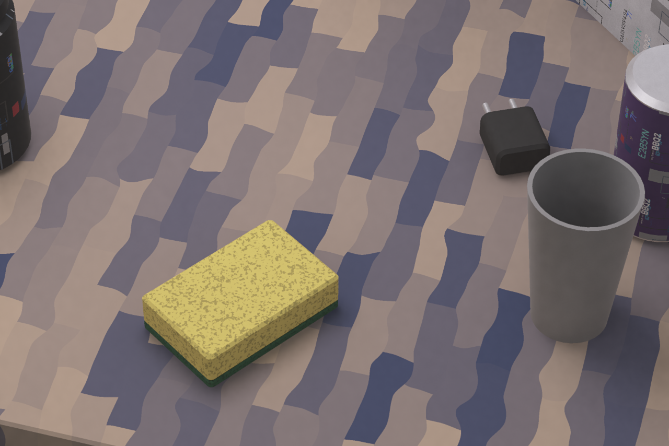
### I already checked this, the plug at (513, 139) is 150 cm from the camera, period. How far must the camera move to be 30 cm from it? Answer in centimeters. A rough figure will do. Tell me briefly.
That comes to 120 cm.

